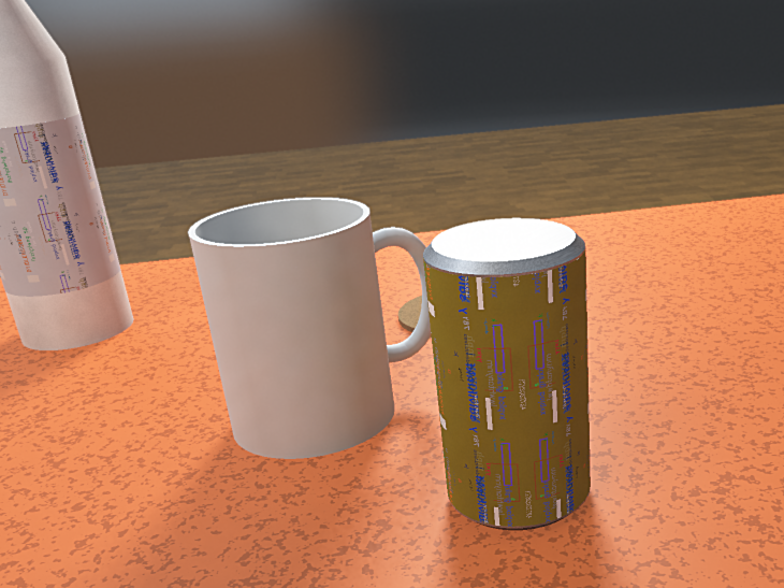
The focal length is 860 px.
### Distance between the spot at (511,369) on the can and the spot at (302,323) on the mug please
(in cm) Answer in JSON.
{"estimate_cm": 12.6}

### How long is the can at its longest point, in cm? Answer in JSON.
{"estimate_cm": 13.1}

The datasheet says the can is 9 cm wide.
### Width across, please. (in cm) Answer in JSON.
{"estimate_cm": 9}

